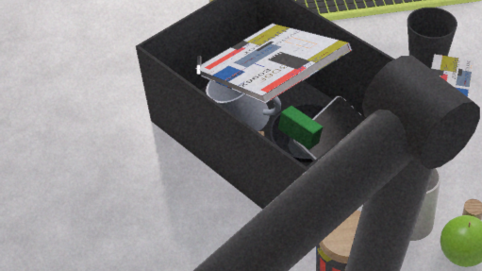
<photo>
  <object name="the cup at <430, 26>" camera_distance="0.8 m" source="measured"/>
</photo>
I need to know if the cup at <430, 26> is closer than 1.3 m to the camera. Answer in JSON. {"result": true}
